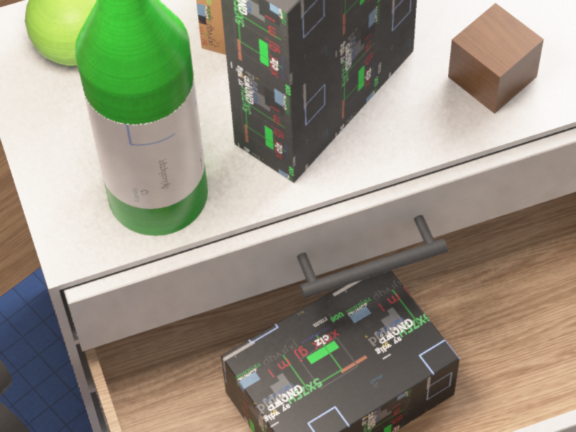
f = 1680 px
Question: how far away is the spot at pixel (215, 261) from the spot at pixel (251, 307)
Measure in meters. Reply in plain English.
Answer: They're about 0.17m apart.

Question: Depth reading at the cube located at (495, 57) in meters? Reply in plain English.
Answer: 1.26m.

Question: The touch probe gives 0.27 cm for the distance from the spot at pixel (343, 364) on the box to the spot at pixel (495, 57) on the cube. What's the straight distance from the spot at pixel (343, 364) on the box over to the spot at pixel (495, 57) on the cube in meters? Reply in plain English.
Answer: It looks closer to 0.27m, so I'd double-check that 0.27 cm.

